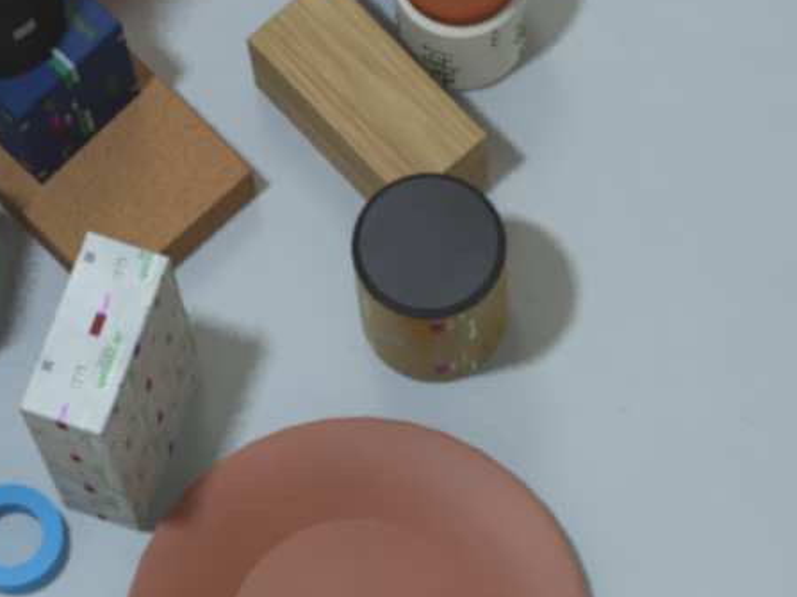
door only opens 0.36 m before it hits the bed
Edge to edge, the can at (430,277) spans 0.07 m.
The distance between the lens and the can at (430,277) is 1.75 m.
